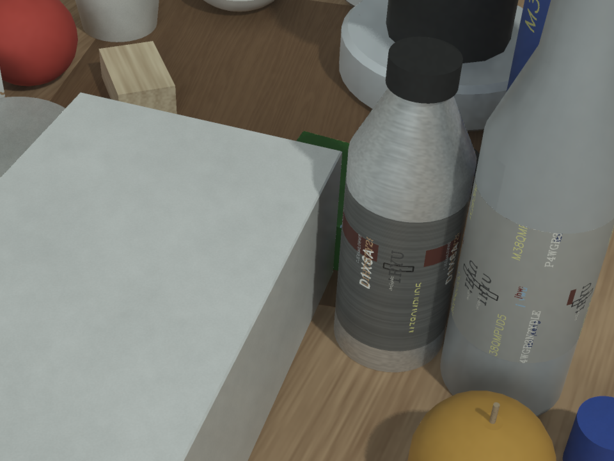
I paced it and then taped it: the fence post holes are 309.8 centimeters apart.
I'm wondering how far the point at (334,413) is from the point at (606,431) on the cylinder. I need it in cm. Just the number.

12.1

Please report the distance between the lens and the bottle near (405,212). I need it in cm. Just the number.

41.4

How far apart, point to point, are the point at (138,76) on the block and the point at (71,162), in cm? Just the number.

18.1

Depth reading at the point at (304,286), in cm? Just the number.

46.5

